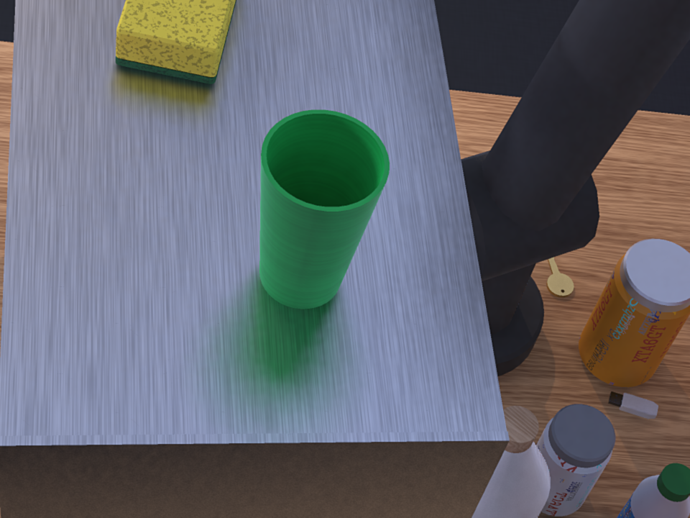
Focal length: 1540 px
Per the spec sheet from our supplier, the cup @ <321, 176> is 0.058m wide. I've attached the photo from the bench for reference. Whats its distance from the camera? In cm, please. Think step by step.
Real size = 5.8 cm (your figure)
Edges: (260, 208), (373, 209)
Size in the image = sqrt((373 - 260)^2 + (209 - 208)^2) = 113 px
Depth = focal length * real size / size in the image = 1540 * 5.8 / 113 = 79.0 cm
